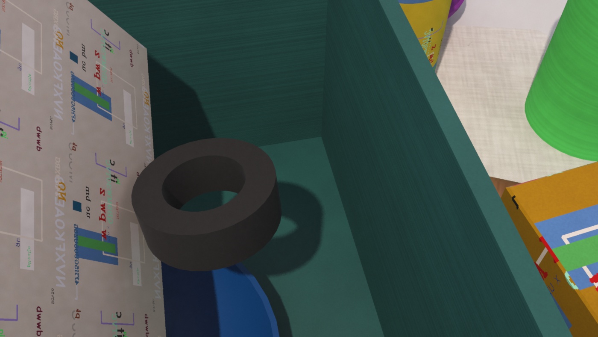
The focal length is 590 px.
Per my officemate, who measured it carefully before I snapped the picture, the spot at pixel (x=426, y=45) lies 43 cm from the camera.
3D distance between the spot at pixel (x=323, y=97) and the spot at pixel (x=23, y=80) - 25 cm
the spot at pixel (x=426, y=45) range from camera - 43 cm
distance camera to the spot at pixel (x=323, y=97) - 43 cm
